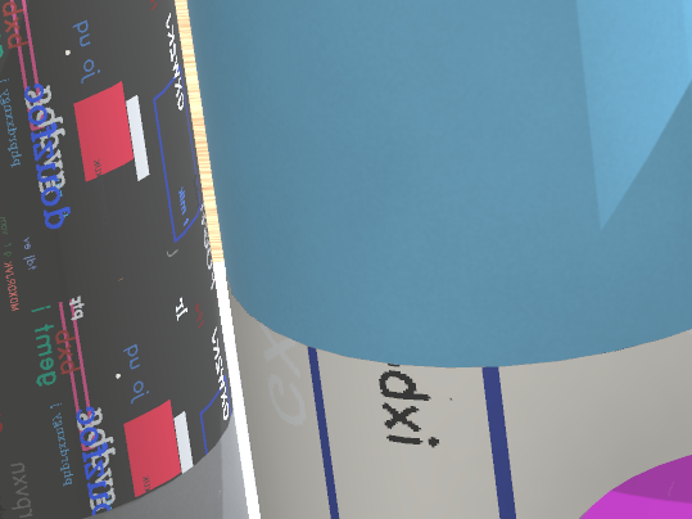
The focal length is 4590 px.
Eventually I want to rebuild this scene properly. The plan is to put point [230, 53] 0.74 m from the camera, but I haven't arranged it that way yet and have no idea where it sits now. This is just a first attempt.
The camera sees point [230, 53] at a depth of 0.628 m.
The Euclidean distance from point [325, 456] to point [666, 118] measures 0.072 m.
